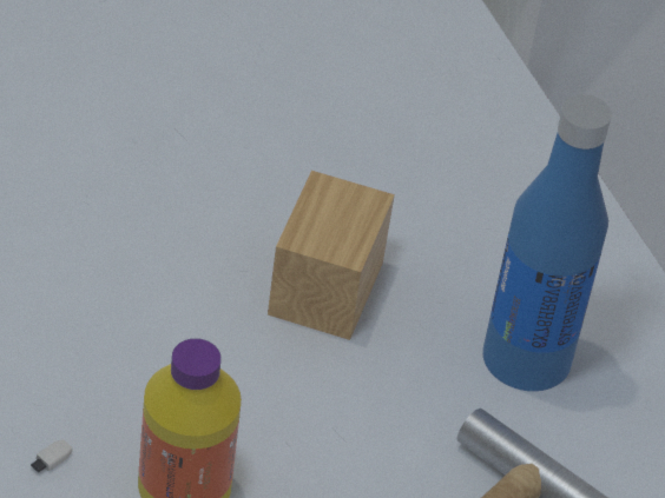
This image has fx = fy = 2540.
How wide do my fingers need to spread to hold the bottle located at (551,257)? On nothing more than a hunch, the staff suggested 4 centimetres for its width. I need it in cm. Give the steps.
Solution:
Distance ≈ 160.1 cm
Edge pixels: (509, 231), (601, 254)
Size in the image = sqrt((601 - 509)^2 + (254 - 231)^2) = 95 px
Actual size = distance * size in the image / focal length = 160.1 * 95 / 2540 = 6.0 cm
